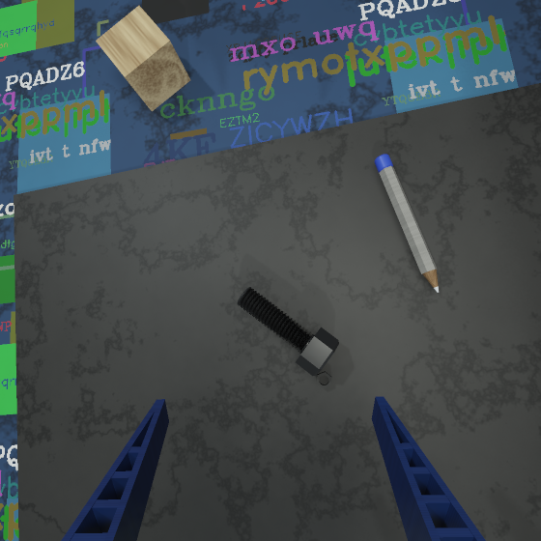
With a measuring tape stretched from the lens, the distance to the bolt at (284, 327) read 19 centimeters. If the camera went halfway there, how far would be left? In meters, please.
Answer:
0.095
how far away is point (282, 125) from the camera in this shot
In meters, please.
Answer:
0.229
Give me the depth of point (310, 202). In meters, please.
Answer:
0.216
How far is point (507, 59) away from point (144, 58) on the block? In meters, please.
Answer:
0.218
